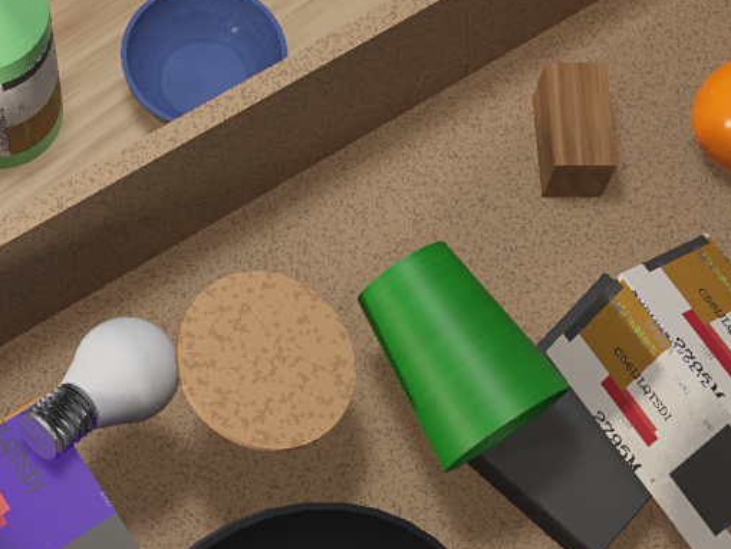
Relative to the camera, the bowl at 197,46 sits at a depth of 99 cm.
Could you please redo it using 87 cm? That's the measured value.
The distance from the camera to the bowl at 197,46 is 87 cm.
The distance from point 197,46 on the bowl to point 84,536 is 28 cm.
